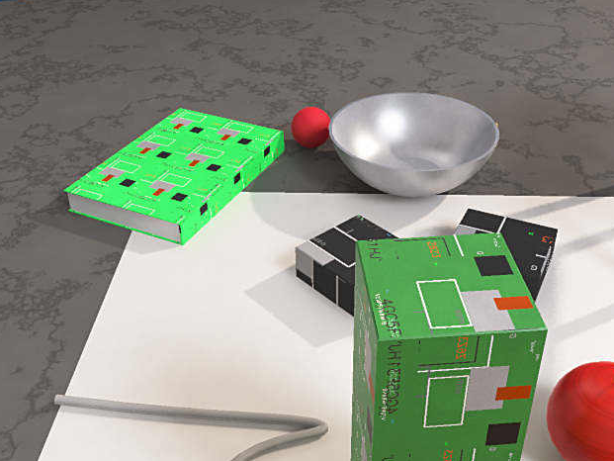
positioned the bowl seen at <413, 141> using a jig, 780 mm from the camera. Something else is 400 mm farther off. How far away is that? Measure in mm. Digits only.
1180
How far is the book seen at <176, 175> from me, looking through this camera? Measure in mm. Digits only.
713
